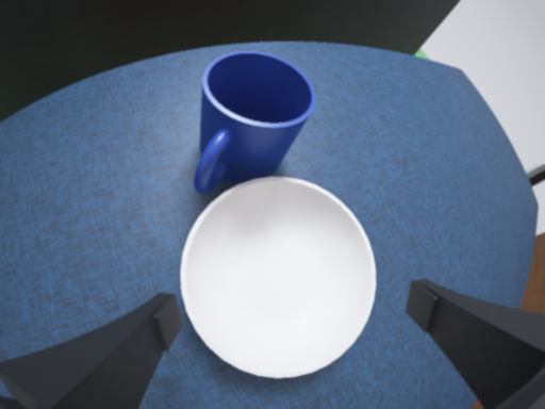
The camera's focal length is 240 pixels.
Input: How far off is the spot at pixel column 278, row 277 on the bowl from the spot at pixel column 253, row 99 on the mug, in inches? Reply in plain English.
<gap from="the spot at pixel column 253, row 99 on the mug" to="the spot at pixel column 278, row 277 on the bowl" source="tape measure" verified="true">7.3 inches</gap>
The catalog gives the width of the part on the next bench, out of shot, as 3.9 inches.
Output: You said it's 7.3 inches.
